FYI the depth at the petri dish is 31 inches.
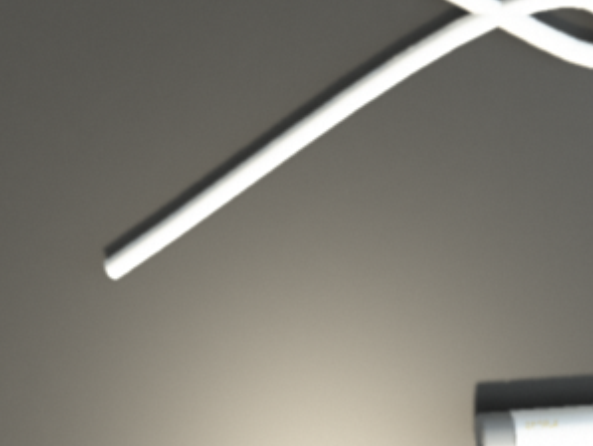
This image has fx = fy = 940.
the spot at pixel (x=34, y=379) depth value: 13.3 inches
